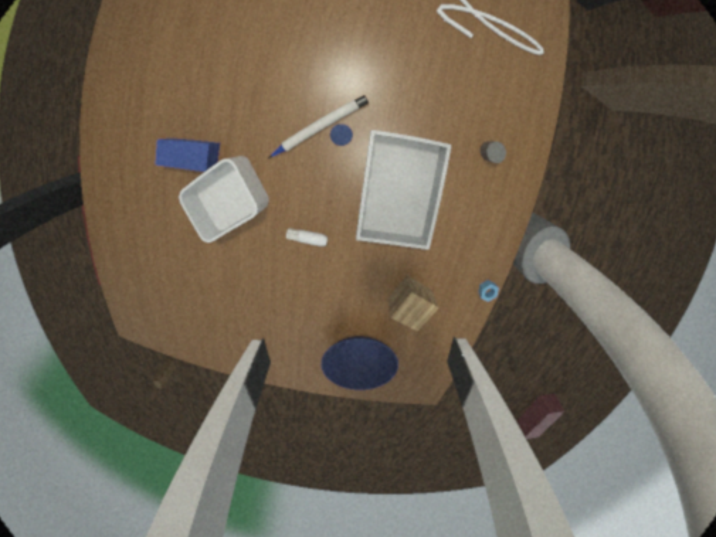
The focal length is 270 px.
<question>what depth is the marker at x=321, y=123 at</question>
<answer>26.3 centimetres</answer>
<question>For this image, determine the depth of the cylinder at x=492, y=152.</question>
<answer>26.1 centimetres</answer>
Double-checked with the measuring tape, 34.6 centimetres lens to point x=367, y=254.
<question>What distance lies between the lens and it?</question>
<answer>34.6 centimetres</answer>
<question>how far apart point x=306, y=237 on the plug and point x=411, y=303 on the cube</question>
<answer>15.2 centimetres</answer>
